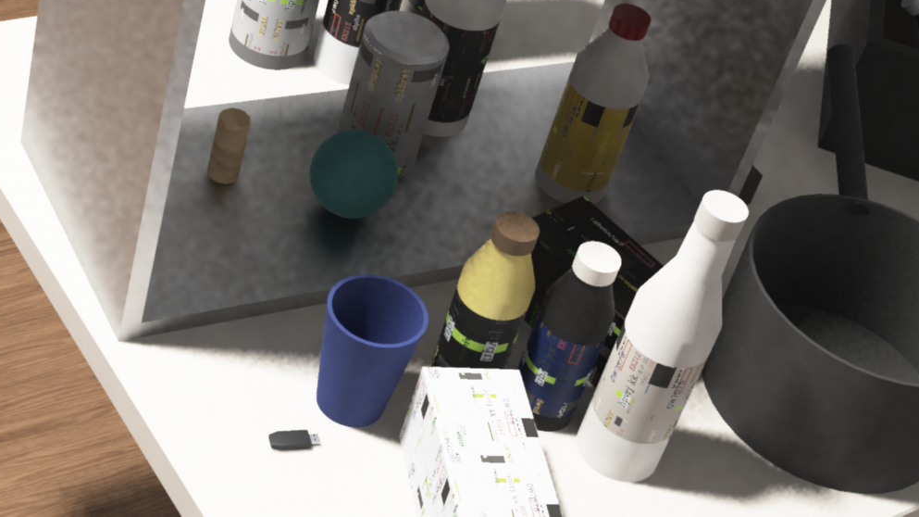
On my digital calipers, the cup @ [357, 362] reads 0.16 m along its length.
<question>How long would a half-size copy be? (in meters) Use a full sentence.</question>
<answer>That comes to 0.08 m.</answer>
